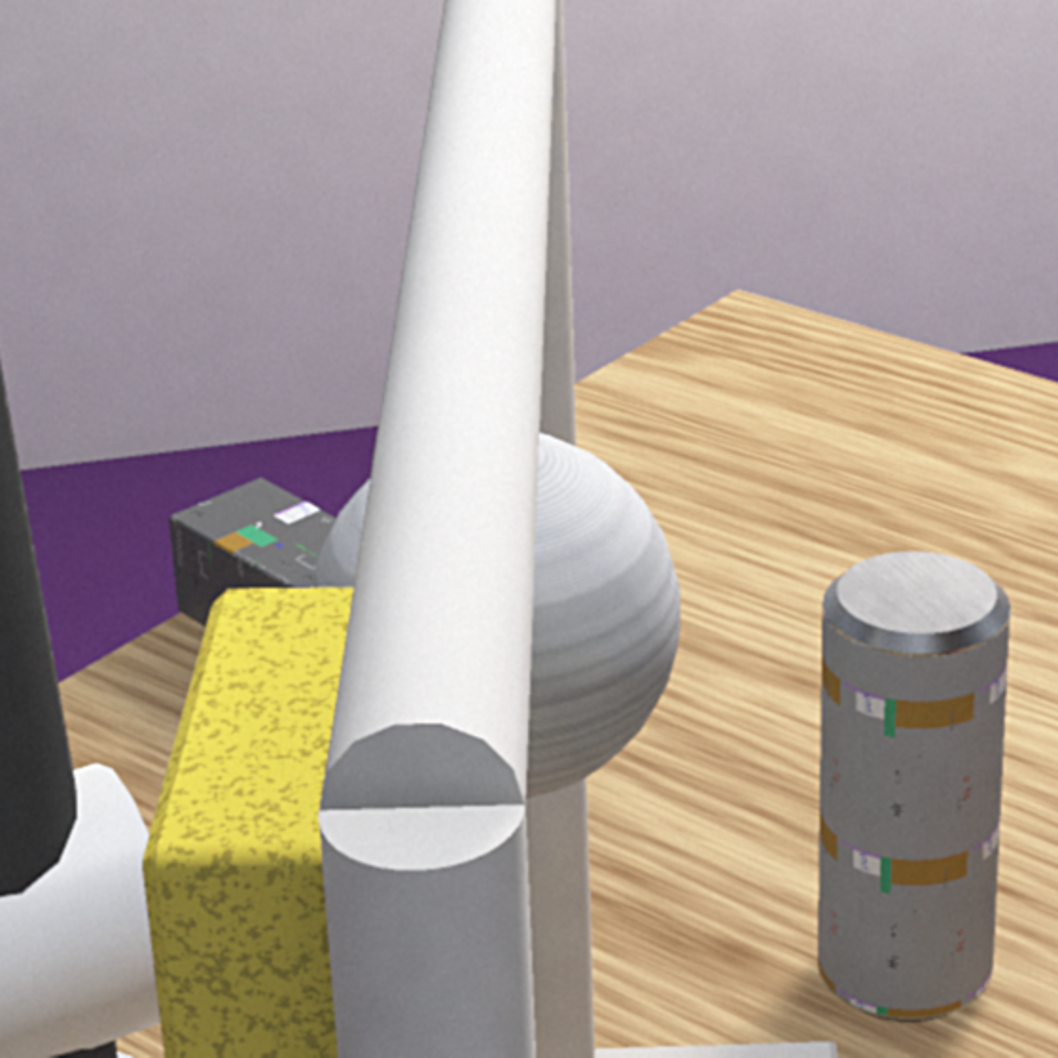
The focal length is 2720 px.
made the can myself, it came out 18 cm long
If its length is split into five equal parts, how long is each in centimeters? 3.6 cm
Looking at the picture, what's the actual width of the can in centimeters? ~6.7 cm
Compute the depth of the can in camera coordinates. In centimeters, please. ~98.1 cm
